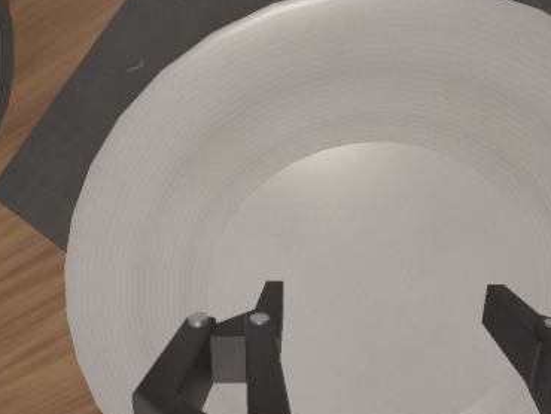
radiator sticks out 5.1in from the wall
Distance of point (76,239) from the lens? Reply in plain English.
Looks like 6.2in.

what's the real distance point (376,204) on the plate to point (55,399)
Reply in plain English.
Straight line: 6.3in.

